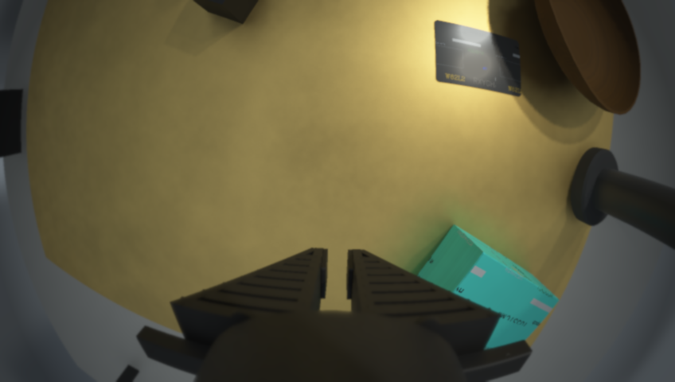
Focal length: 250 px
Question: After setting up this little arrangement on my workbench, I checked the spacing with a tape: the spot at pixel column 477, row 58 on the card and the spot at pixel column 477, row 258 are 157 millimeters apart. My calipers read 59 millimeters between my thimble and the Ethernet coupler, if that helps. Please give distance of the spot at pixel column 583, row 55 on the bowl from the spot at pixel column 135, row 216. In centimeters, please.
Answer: 51.4

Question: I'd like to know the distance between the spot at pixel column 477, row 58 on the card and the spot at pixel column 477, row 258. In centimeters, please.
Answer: 15.7

